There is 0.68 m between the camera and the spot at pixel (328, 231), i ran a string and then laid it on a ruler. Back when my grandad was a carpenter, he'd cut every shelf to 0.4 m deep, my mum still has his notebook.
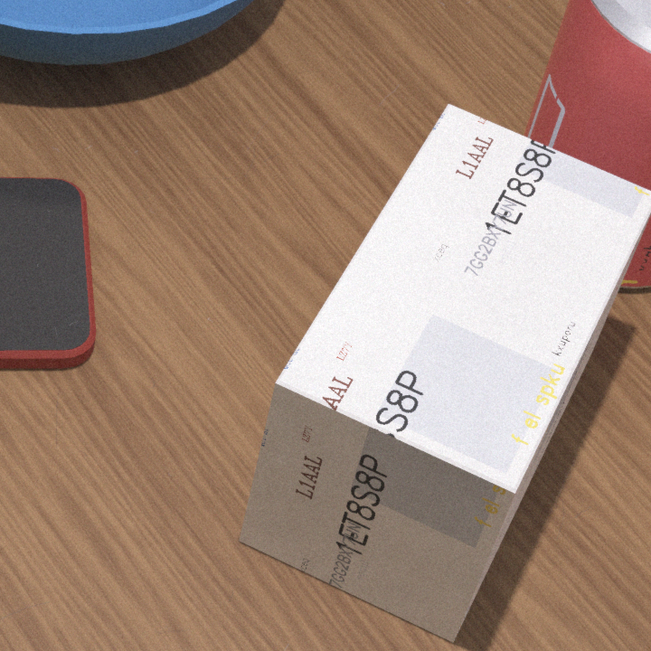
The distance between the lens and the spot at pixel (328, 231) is 0.68 m.
